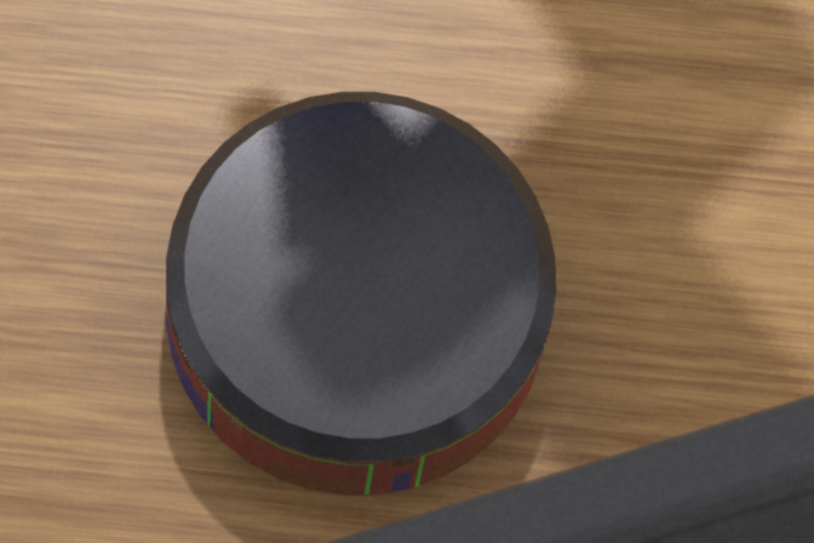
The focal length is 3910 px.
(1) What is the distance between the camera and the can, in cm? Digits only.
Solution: 84.4
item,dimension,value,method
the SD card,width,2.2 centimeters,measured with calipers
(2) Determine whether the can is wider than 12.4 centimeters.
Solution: No
